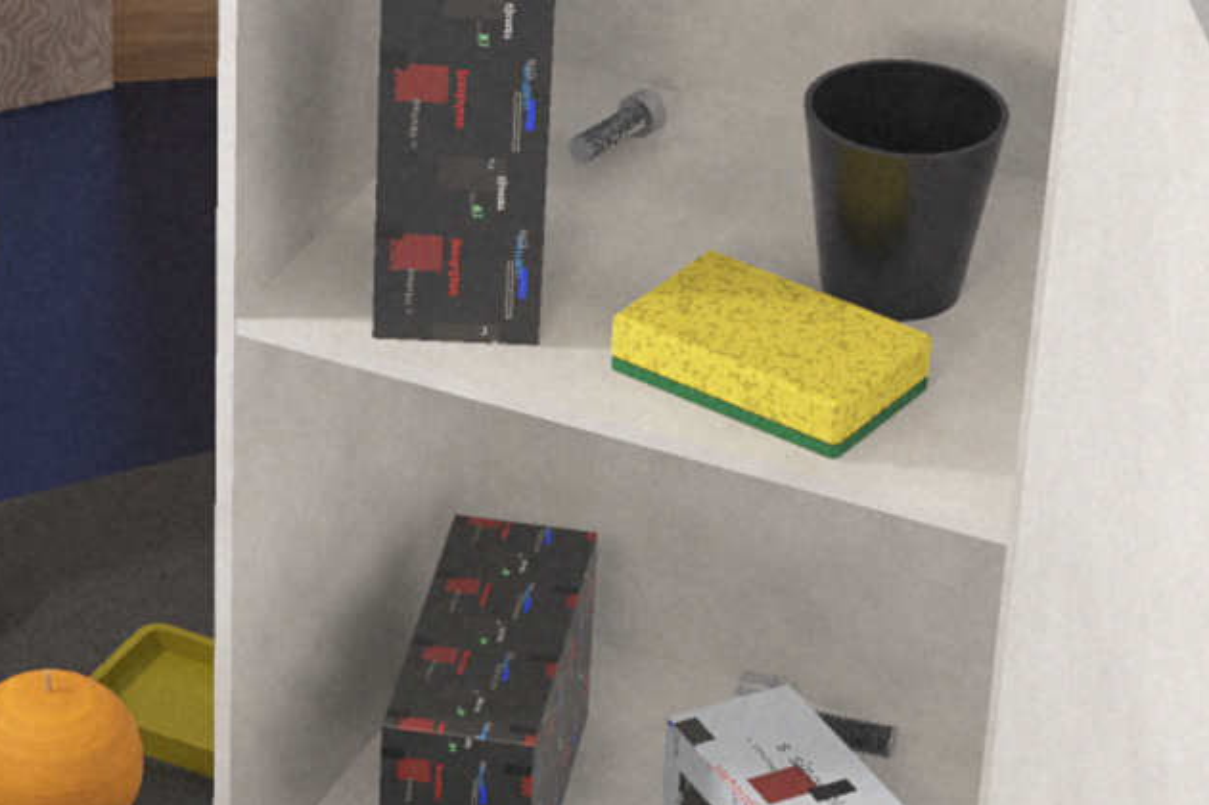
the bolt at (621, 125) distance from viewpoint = 2.06 m
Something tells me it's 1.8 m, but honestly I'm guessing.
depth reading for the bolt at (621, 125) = 2.06 m
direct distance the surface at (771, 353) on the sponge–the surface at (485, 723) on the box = 0.25 m
